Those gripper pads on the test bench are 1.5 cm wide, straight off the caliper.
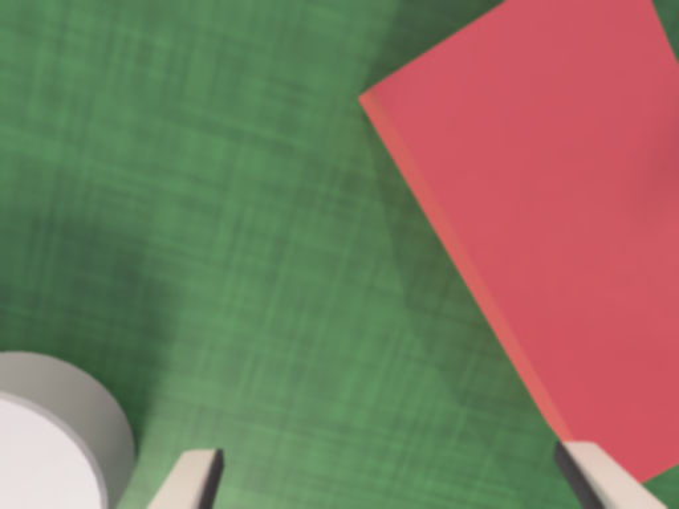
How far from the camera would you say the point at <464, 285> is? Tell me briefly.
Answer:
That's 14.7 cm.
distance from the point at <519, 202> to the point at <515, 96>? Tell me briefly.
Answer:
Straight line: 2.1 cm.
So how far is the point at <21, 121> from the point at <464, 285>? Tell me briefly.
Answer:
Close to 12.5 cm.
